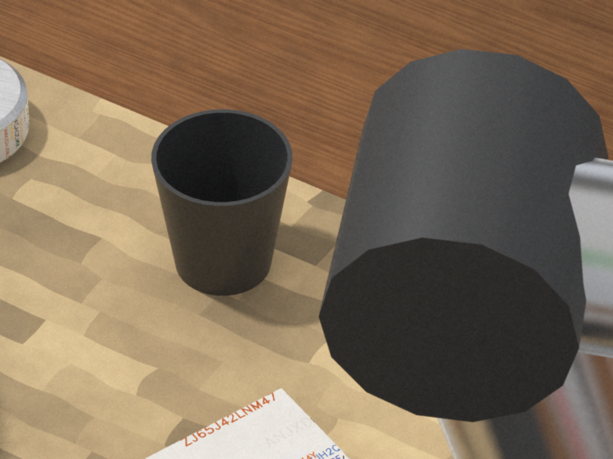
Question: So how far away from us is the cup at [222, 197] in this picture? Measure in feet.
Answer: 6.7 feet

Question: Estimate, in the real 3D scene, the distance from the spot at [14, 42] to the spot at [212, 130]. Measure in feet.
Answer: 4.2 feet

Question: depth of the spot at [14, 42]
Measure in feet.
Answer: 10.6 feet

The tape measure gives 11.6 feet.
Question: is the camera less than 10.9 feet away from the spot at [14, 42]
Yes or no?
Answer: no

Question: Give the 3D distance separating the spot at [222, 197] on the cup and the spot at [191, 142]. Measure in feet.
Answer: 0.2 feet

